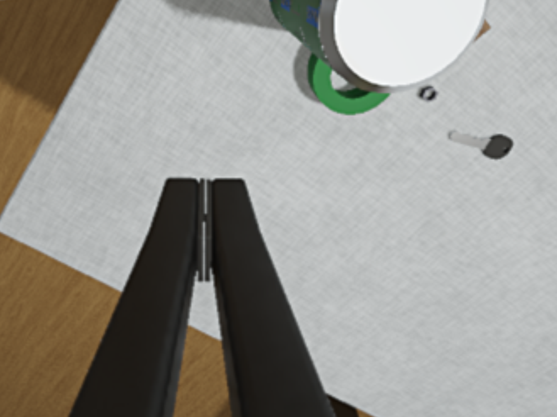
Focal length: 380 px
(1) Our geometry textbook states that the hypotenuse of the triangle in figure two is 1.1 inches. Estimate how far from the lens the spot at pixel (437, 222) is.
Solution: Somewhere near 13.8 inches.
